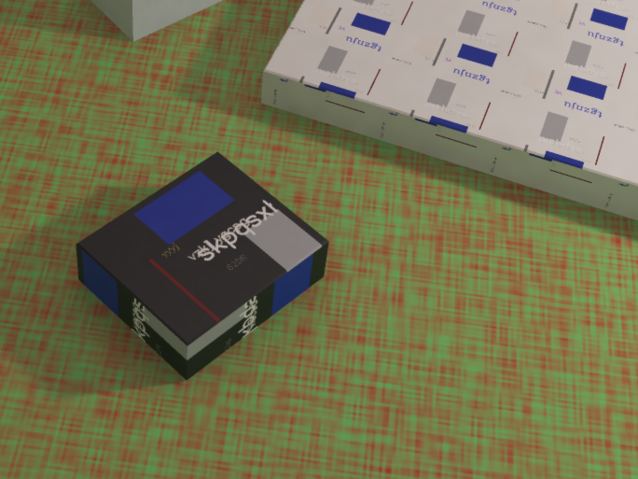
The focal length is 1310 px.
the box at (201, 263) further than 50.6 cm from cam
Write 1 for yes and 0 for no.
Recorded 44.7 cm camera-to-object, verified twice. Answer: 0
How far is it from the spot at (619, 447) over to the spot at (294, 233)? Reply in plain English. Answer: A string stretched from the spot at (619, 447) to the spot at (294, 233) would measure 13.1 cm.
